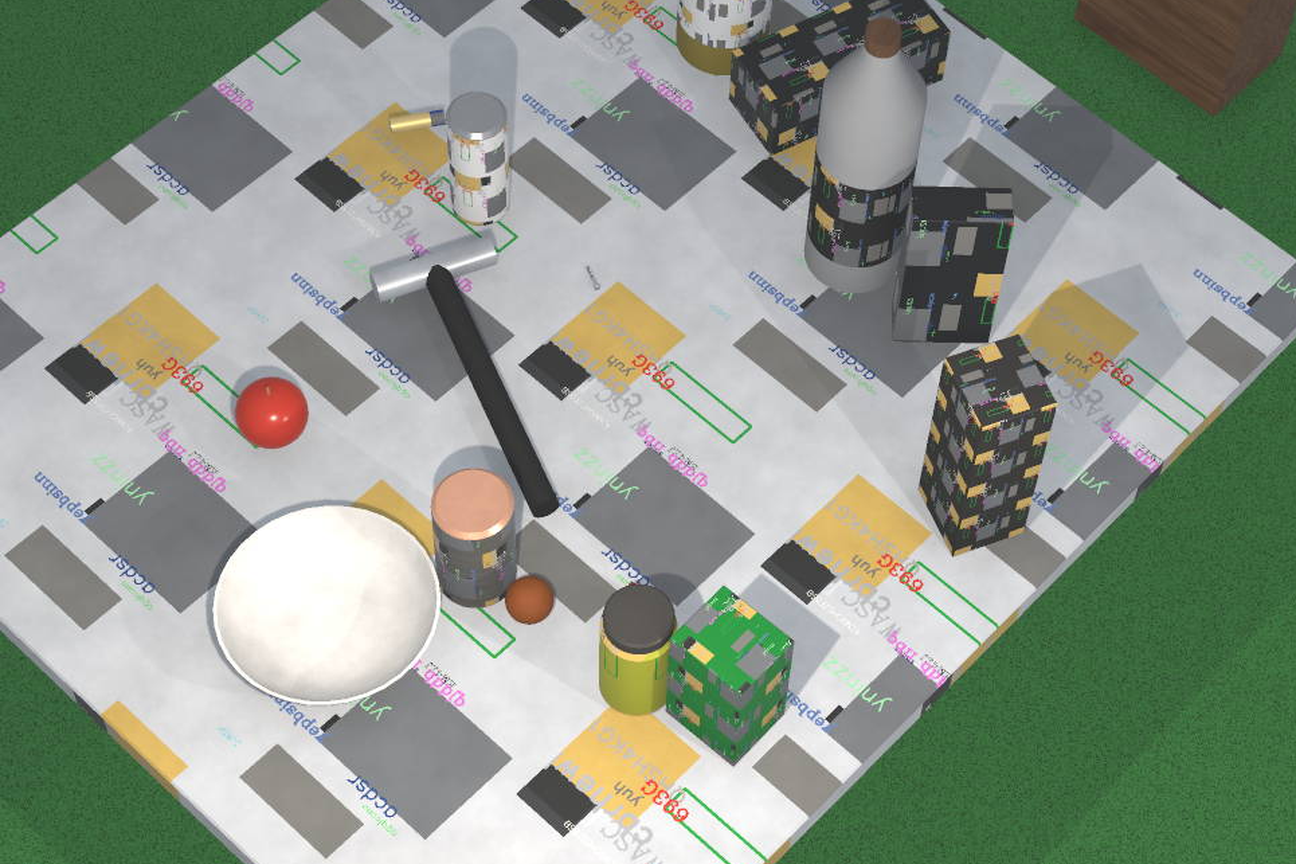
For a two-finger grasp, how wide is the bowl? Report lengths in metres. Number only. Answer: 0.18
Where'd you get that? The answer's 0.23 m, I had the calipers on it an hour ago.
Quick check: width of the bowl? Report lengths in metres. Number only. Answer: 0.23
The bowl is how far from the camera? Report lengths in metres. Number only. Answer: 2.93
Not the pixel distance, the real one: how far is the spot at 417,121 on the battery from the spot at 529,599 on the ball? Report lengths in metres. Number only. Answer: 0.67
